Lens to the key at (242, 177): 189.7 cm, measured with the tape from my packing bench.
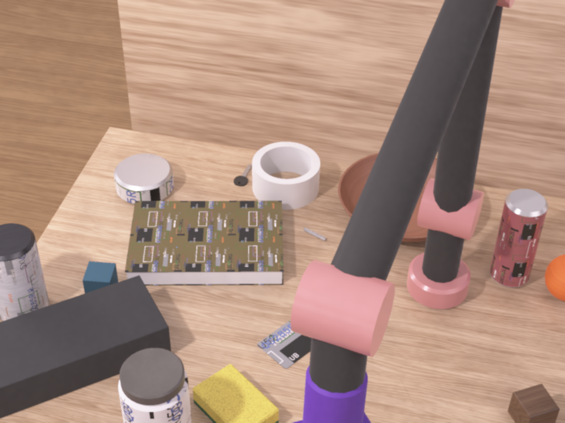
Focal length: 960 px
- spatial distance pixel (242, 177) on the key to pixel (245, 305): 33.8 cm
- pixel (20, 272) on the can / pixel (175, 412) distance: 37.9 cm
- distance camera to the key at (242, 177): 189.7 cm
